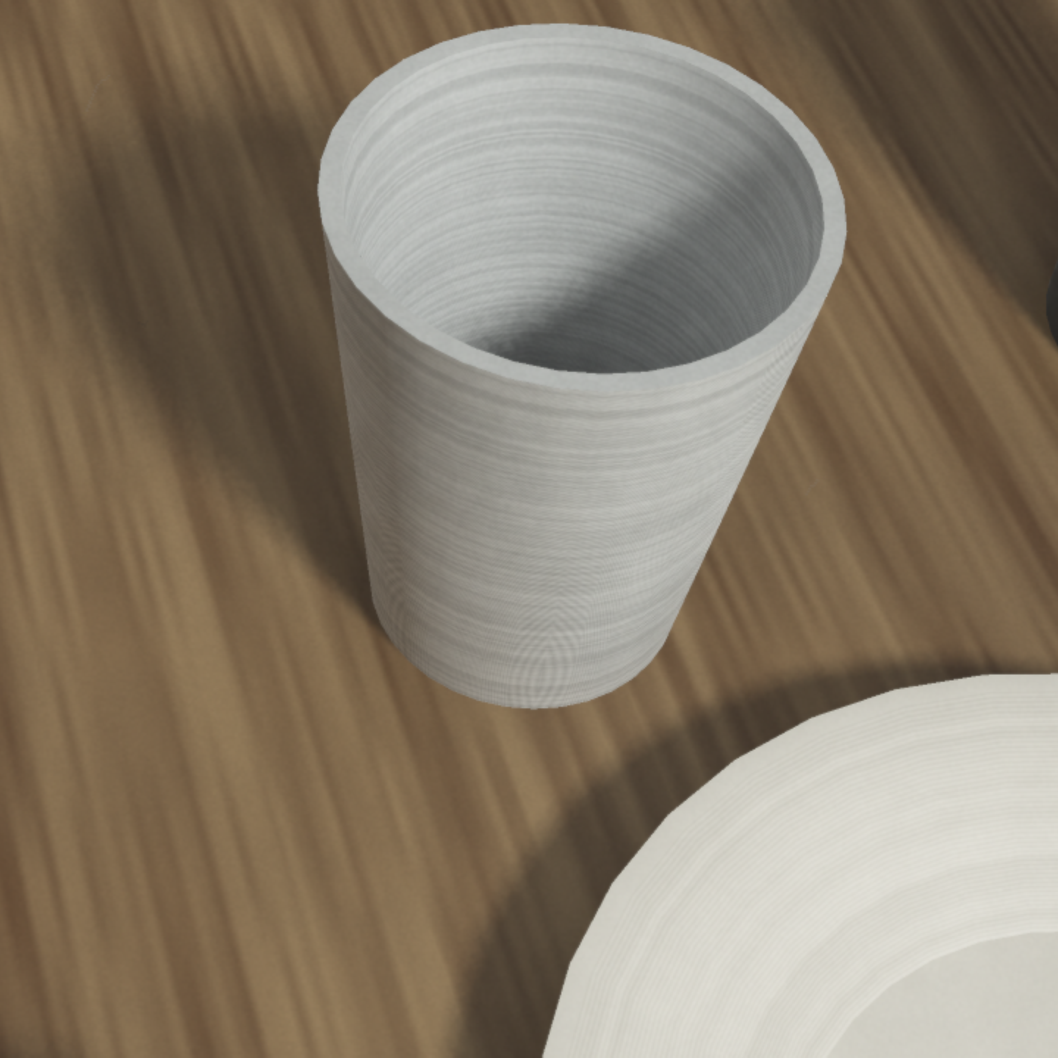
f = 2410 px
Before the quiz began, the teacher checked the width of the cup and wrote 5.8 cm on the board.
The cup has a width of 5.8 cm.
